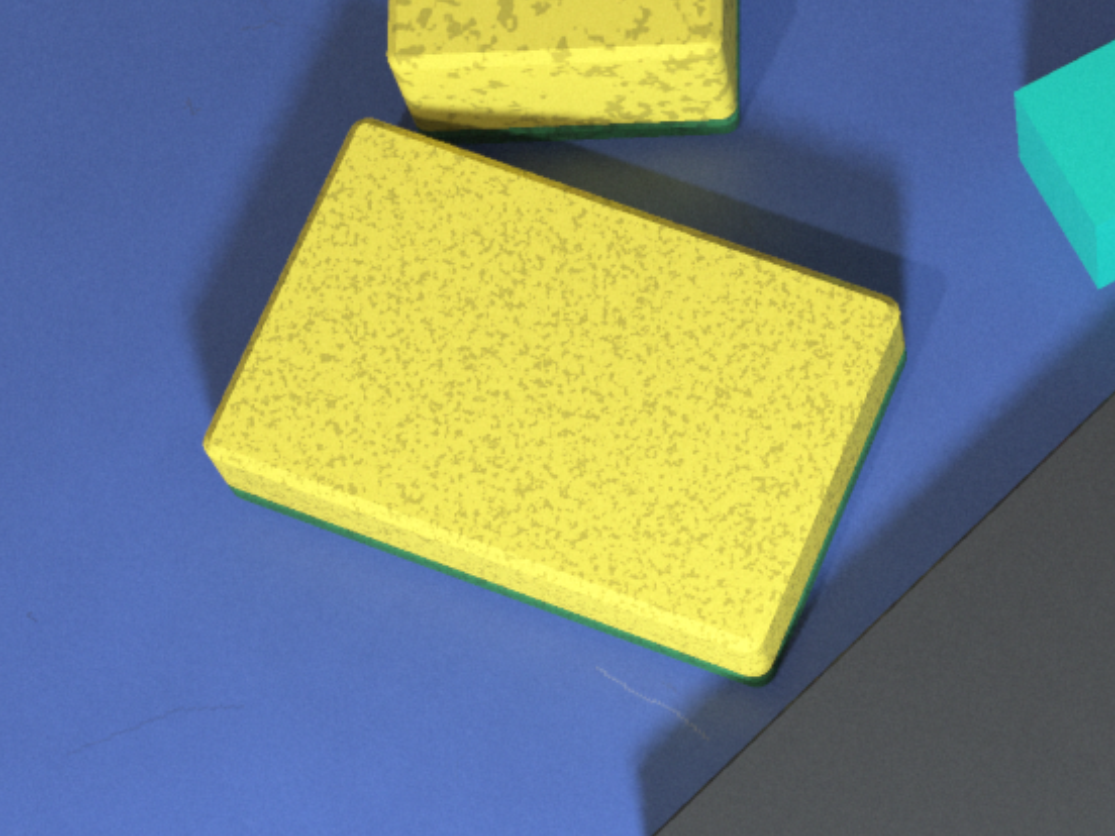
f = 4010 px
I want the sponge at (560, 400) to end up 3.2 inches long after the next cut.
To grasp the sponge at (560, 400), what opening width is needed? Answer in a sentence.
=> I'd estimate 2.9 inches.
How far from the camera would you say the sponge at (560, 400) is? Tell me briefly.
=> About 28.4 inches from the camera.
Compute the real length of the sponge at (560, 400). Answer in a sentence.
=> I make the sponge at (560, 400) about 4.4 inches.
